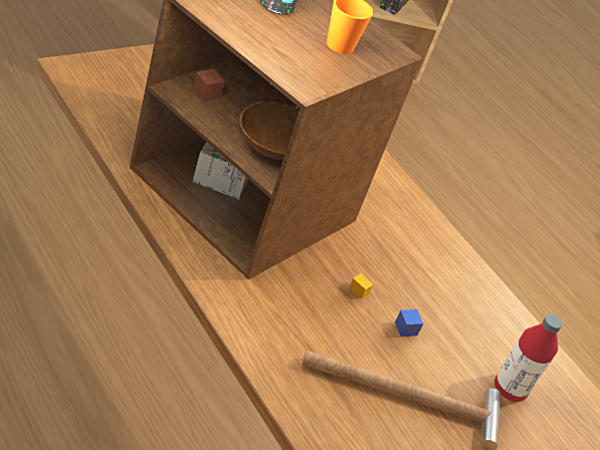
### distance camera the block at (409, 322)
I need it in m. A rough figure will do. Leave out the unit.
1.8

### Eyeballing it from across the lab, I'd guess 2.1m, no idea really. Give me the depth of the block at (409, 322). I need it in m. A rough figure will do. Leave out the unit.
1.8

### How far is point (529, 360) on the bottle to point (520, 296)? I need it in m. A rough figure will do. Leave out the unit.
1.5

